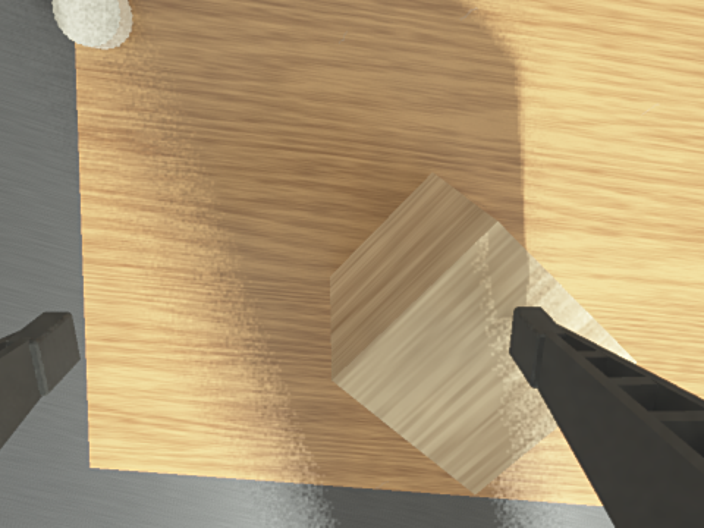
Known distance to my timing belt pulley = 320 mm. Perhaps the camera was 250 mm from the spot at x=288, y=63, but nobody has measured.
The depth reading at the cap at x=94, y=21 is 174 mm.
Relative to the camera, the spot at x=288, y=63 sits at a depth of 192 mm.
